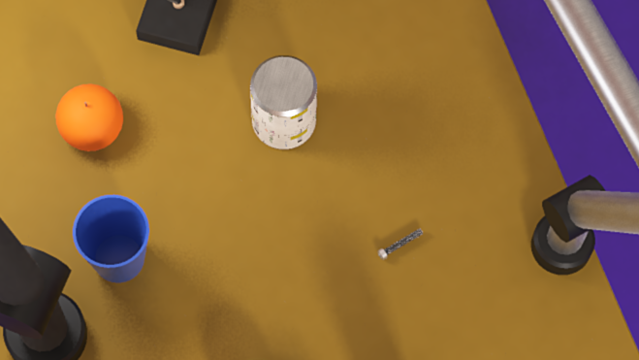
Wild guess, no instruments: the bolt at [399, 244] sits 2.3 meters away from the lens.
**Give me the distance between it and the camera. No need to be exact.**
2.1 meters

